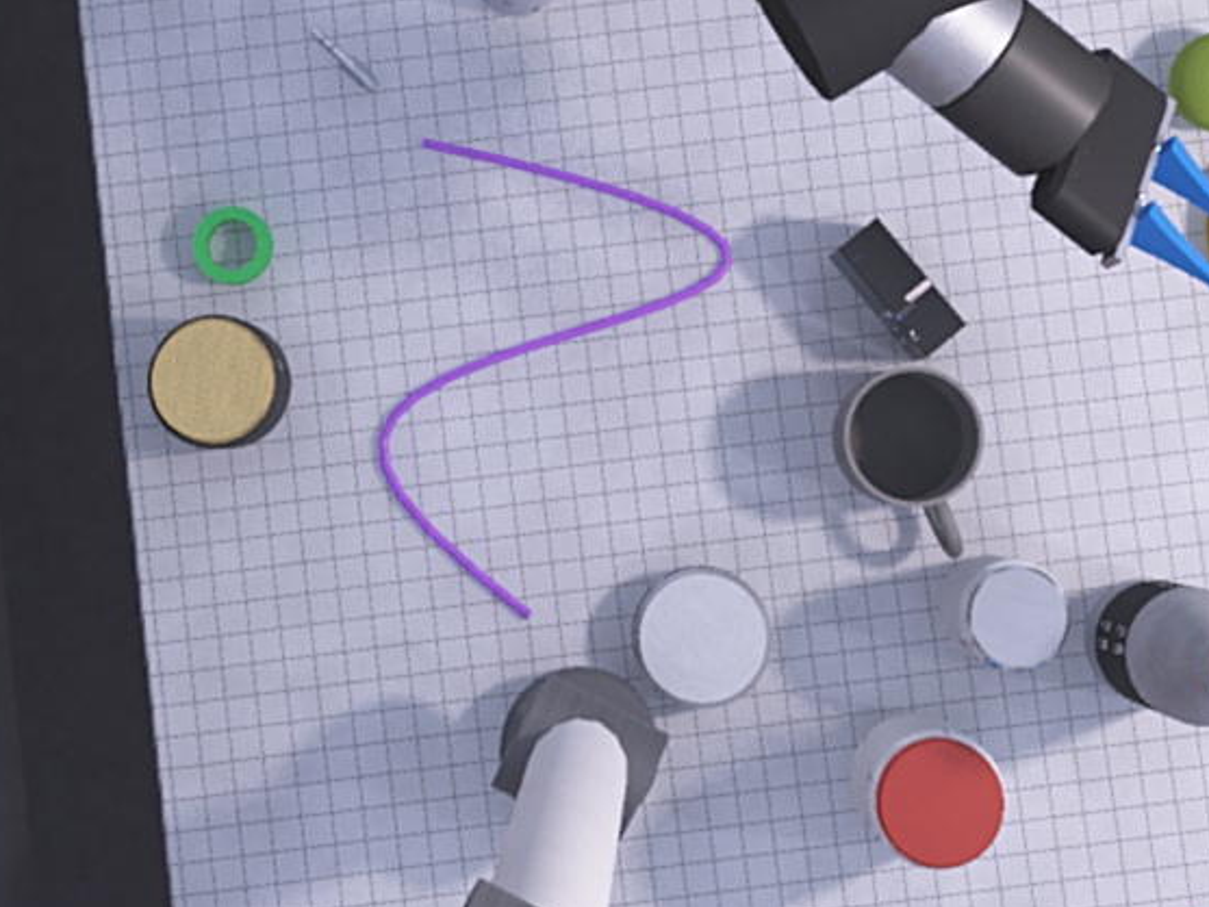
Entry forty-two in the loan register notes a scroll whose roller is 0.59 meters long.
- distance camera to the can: 2 meters
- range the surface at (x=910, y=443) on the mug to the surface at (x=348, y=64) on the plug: 0.4 meters
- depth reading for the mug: 2 meters
